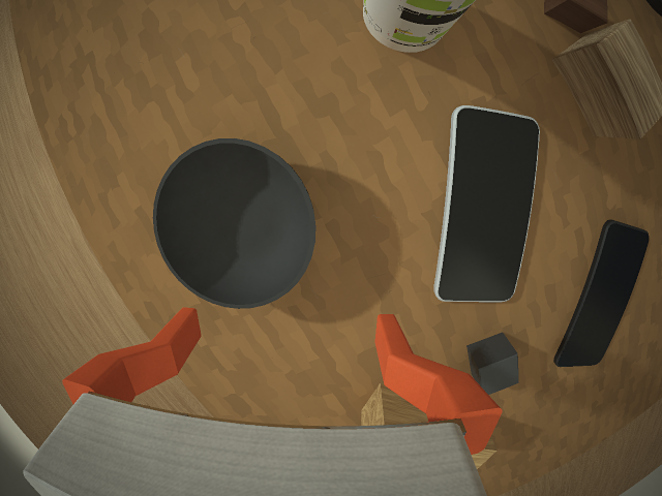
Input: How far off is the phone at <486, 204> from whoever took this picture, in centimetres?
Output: 20.8
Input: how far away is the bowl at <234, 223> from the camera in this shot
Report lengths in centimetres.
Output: 22.7
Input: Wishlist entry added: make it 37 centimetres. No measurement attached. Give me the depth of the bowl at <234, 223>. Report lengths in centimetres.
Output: 22.7
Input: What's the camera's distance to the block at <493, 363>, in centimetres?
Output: 21.9
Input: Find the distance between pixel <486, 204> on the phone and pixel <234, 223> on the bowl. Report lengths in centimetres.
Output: 18.1
